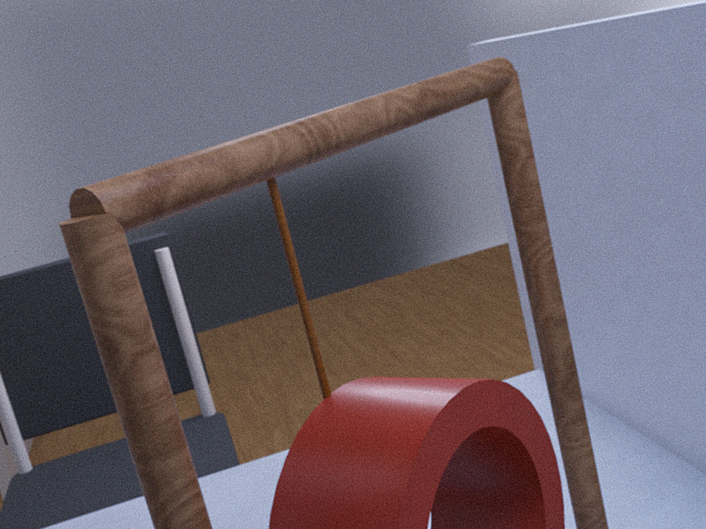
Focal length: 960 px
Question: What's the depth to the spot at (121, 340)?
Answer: ~9.8 inches.

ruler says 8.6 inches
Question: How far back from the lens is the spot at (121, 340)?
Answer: 8.6 inches.

